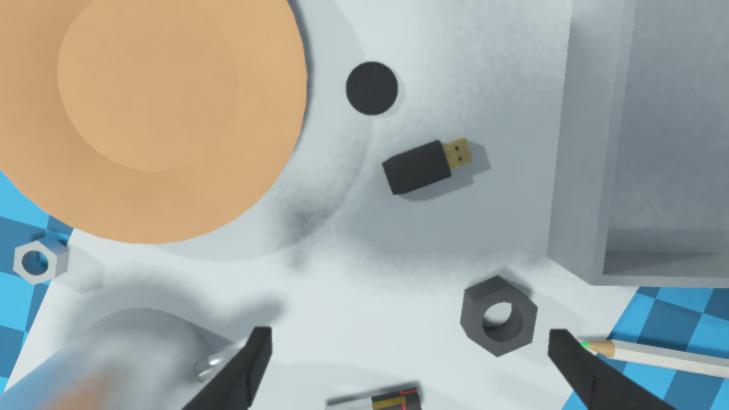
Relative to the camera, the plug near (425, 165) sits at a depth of 218 millimeters.
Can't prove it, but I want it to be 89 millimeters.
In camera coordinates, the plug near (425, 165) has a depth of 218 millimeters.
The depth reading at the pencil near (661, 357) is 237 millimeters.
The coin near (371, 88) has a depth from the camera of 217 millimeters.
